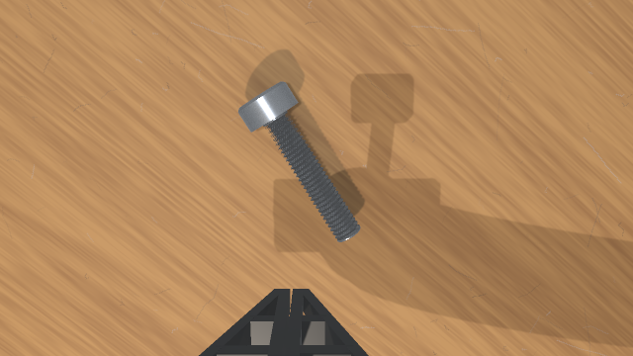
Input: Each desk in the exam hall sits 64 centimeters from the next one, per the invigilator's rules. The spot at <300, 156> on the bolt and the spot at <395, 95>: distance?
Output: They're about 8.3 centimeters apart.
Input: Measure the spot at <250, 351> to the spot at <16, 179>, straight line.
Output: It's about 33 centimeters.
